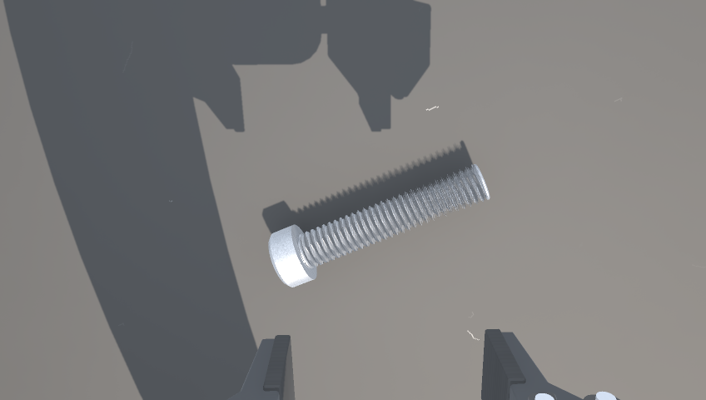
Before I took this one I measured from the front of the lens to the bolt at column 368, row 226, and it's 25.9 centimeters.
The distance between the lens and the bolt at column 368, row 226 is 25.9 centimeters.
